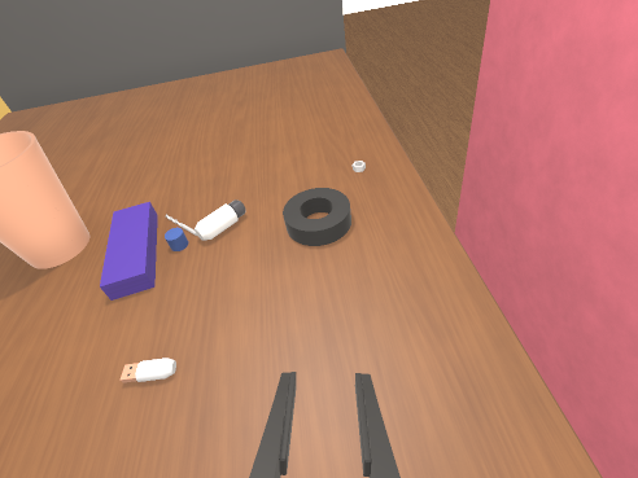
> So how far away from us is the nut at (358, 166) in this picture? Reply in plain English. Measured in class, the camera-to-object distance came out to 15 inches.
15 inches.
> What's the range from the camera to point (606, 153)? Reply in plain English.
18.7 inches.
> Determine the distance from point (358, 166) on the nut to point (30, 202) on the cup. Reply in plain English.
Straight line: 11.3 inches.
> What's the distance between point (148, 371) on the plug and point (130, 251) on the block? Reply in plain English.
Straight line: 4.6 inches.
